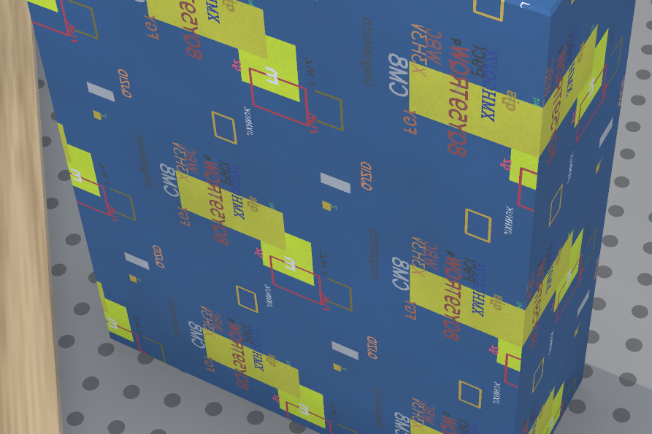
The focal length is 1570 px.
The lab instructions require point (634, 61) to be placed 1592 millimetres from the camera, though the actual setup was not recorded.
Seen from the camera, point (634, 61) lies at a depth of 620 millimetres.
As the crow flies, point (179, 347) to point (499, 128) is 191 millimetres.
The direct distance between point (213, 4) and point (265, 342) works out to 139 millimetres.
